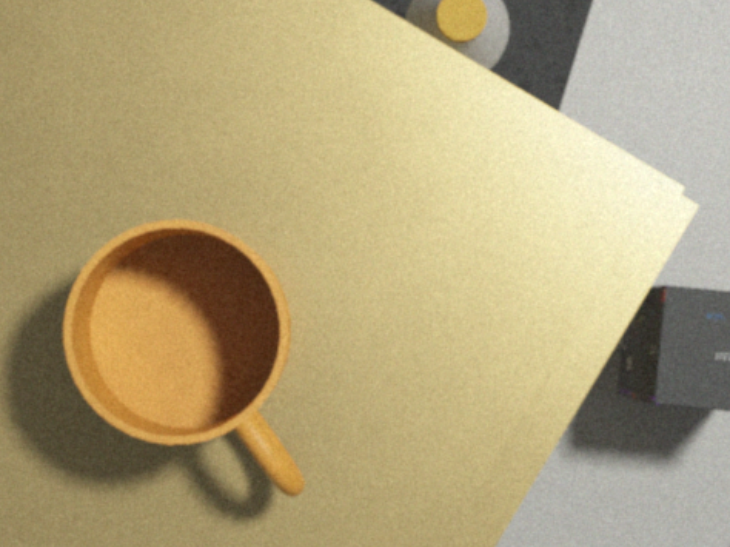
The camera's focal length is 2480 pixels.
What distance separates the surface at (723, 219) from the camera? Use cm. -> 168 cm
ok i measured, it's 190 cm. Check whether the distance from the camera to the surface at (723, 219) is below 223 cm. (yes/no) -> yes
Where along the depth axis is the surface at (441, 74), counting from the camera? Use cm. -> 116 cm
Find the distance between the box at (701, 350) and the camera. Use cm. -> 168 cm
